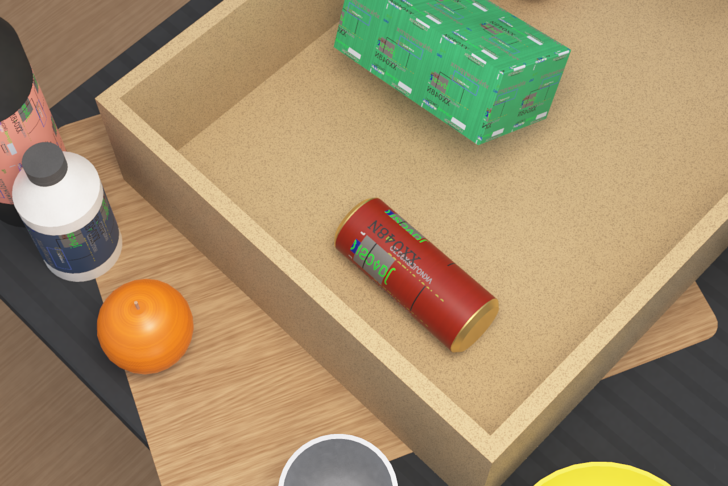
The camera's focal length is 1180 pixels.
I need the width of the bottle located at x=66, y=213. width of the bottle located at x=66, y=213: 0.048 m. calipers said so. 0.048 m
